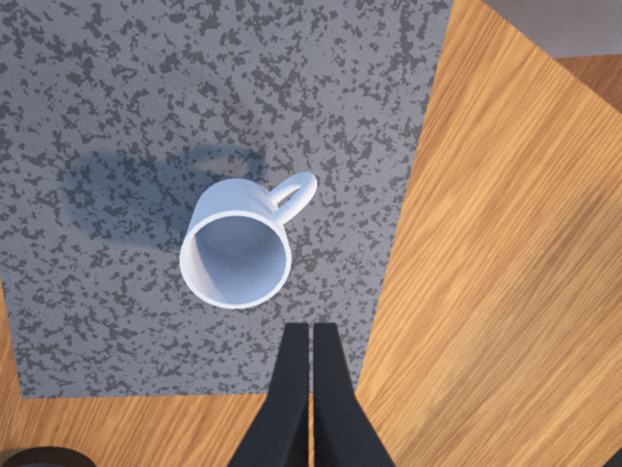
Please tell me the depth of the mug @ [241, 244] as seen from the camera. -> 30.5 centimeters.
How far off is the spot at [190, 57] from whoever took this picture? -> 25.1 centimeters.
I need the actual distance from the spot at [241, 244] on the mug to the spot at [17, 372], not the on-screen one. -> 22.5 centimeters.
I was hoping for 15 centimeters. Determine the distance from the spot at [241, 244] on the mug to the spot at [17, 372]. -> 22.5 centimeters.
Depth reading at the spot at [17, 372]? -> 31.8 centimeters.
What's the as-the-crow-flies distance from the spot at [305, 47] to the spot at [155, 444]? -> 39.6 centimeters.
